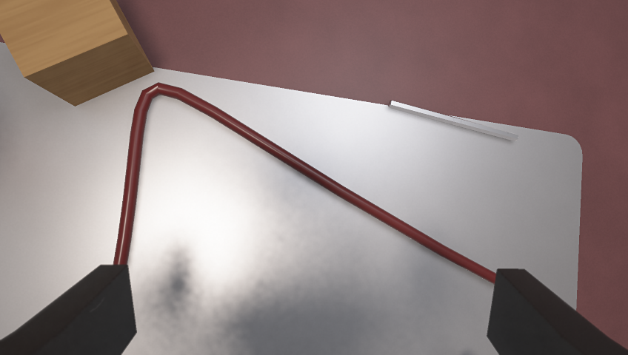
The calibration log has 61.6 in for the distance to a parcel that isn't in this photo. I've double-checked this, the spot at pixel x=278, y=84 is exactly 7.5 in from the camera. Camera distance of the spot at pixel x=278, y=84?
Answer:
7.5 in
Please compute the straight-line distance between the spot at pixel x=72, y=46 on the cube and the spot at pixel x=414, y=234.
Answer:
6.6 in
